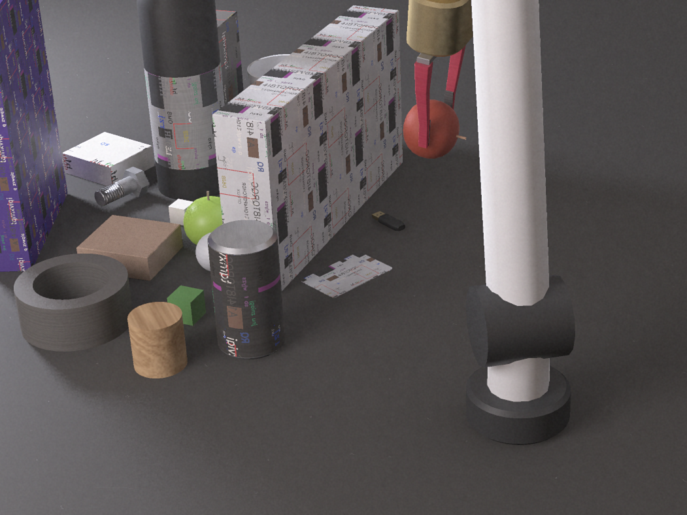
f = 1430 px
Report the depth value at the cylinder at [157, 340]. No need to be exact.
1.3 meters
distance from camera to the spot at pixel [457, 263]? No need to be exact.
1.5 meters
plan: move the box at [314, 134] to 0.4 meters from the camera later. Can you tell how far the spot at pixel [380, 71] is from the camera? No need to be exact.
1.6 meters
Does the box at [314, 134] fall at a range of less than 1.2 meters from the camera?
no
